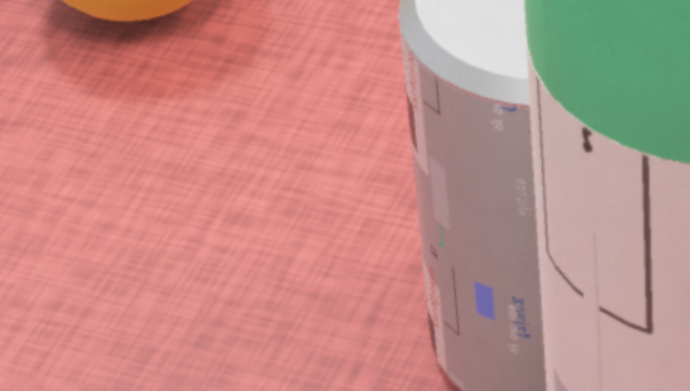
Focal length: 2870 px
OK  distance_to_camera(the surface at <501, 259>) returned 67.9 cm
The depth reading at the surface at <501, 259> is 67.9 cm.
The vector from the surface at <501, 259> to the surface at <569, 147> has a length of 11.3 cm.
